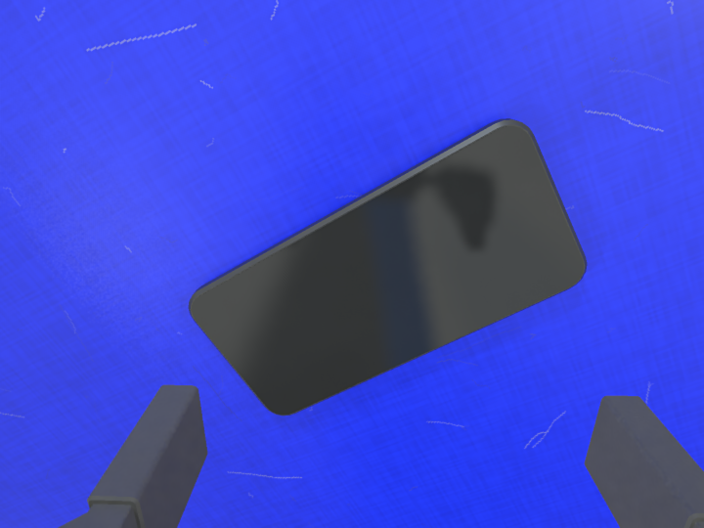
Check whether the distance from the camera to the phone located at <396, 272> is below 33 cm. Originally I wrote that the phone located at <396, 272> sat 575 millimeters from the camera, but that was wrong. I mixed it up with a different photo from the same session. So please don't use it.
Yes

